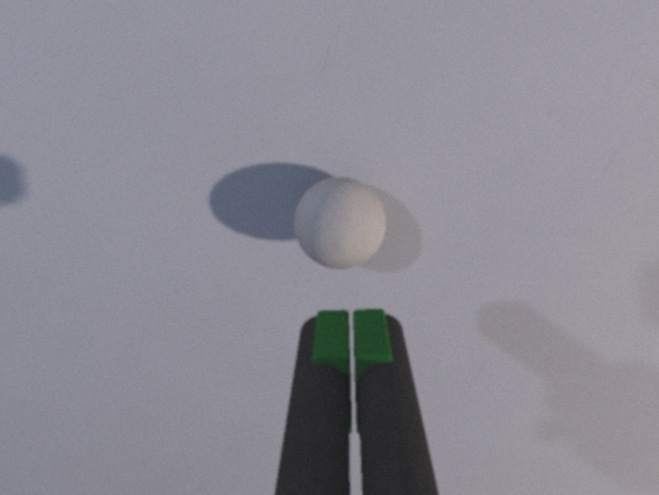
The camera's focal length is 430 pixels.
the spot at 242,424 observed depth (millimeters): 304
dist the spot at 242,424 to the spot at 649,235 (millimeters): 278
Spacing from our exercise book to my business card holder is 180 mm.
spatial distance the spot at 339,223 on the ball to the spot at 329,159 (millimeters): 43
